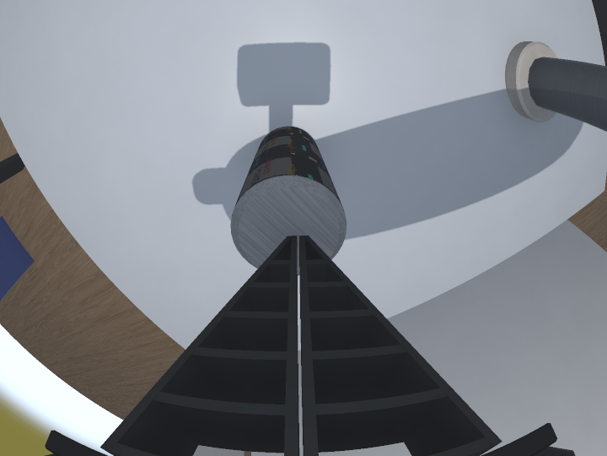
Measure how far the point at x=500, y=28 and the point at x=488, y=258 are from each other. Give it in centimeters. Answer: 28.8 cm
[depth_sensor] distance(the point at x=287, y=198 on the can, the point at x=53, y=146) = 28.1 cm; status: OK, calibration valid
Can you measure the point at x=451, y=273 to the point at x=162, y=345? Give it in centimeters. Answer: 192.9 cm
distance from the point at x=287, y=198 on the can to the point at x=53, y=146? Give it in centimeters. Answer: 28.1 cm
